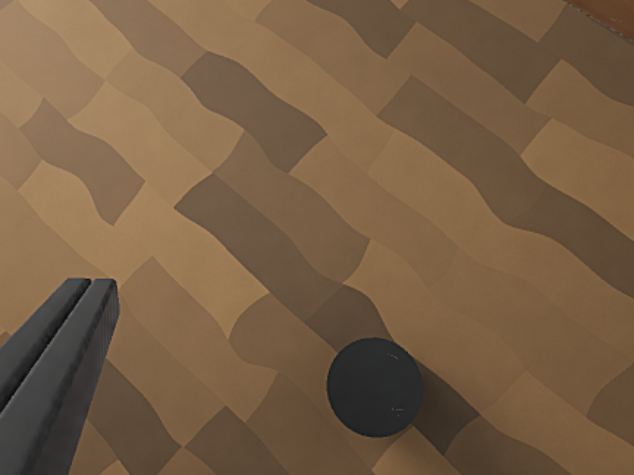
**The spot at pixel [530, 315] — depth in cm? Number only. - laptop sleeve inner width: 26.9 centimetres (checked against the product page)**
24.8

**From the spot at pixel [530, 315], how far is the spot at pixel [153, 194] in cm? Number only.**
17.7

